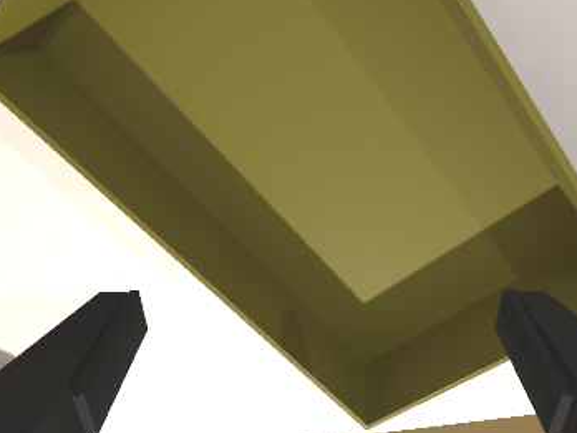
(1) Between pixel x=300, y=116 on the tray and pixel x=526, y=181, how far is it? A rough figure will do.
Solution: 10 centimetres
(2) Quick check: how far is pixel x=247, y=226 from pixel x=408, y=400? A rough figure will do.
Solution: 11 centimetres
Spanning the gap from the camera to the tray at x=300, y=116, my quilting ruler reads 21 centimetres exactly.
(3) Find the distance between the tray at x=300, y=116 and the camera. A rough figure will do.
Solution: 21 centimetres
